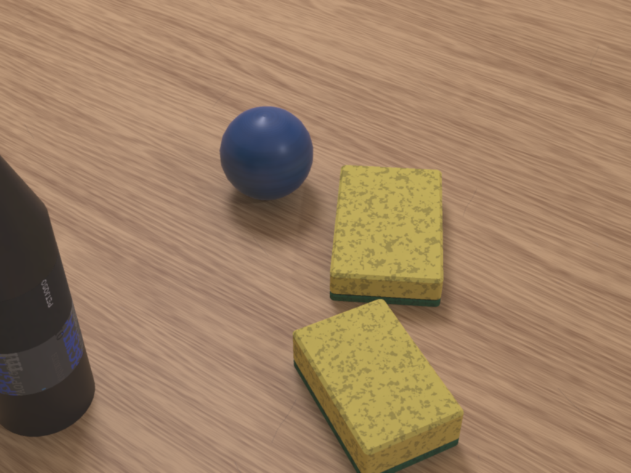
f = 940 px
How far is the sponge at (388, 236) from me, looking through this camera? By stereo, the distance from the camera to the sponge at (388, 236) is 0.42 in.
0.42 in can't be right. It looks like about 24.5 in.
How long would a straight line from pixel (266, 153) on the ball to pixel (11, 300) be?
9 in
